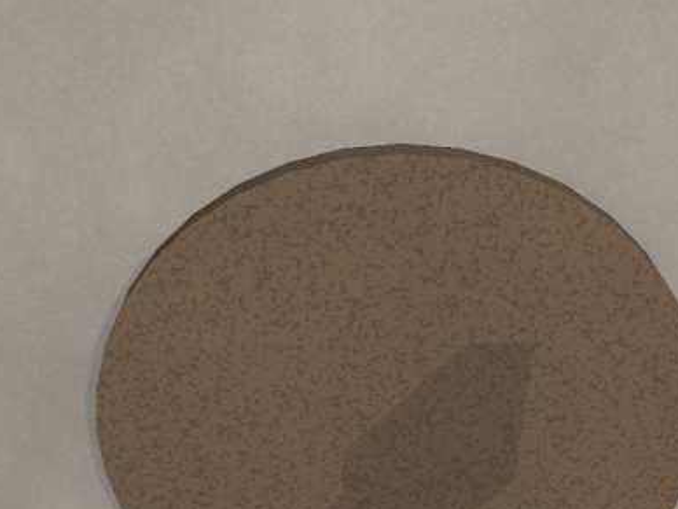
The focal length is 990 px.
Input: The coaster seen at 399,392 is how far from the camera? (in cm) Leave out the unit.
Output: 15
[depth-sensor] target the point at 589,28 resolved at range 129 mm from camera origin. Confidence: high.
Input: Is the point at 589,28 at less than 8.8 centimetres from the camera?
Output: no
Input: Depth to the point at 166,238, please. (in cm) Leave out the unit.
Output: 14.3
